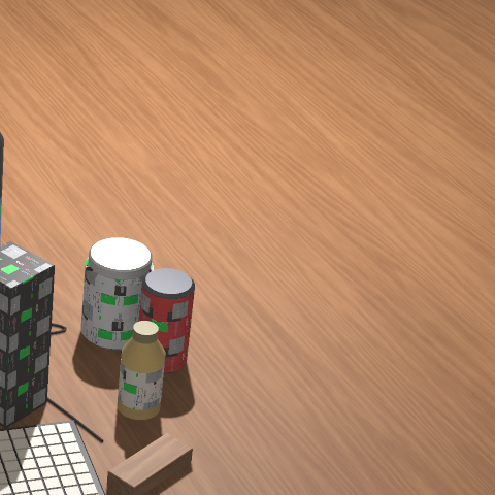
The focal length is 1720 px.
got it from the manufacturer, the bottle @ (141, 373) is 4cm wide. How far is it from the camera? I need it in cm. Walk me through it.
Physical size = 4.0 cm (your figure)
Endpoints: (120, 368), (163, 372)
Size in the image = √((163 - 120)² + (372 - 368)²) = 43 px
Distance = focal length × physical size / size in the image = 1720 × 4.0 / 43 = 160.0 cm
